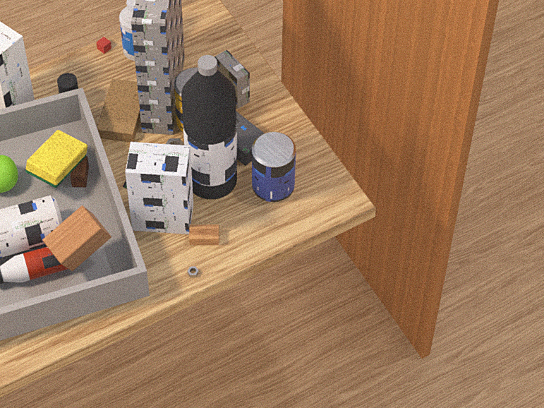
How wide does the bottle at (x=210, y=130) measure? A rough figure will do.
About 9 centimetres.
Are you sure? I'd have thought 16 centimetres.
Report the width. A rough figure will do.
About 9 centimetres.
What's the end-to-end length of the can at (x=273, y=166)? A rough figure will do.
About 12 centimetres.
